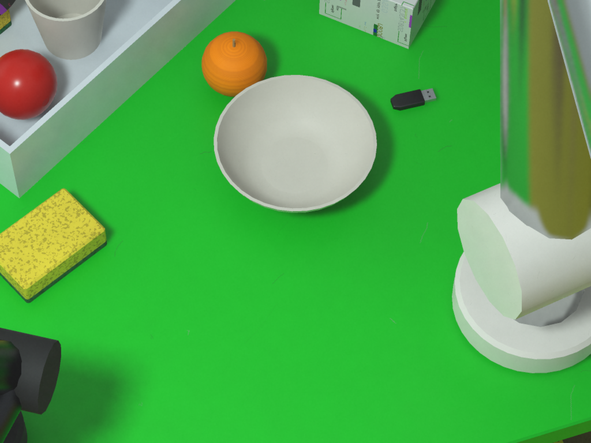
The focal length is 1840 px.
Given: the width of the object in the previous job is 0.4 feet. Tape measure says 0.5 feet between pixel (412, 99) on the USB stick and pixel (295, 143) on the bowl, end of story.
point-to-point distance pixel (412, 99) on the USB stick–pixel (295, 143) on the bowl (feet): 0.5
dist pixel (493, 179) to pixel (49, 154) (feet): 1.7
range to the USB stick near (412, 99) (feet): 7.1
